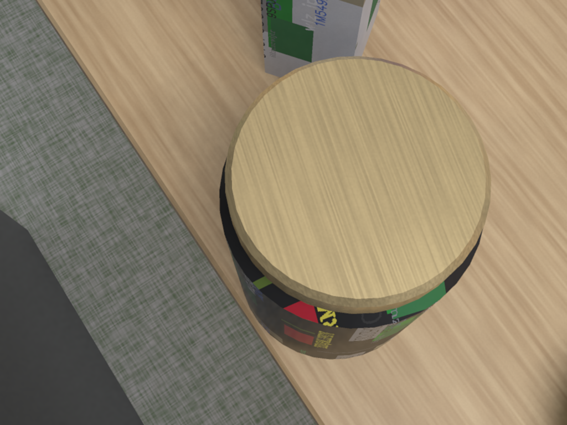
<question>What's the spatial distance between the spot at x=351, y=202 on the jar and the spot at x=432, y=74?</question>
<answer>17.3 centimeters</answer>
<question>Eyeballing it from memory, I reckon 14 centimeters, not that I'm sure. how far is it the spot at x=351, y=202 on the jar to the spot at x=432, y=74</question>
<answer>17.3 centimeters</answer>
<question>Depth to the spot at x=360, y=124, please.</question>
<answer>20.2 centimeters</answer>
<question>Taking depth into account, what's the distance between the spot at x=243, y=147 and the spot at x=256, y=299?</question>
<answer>6.2 centimeters</answer>
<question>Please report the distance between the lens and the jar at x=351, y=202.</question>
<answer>19.6 centimeters</answer>
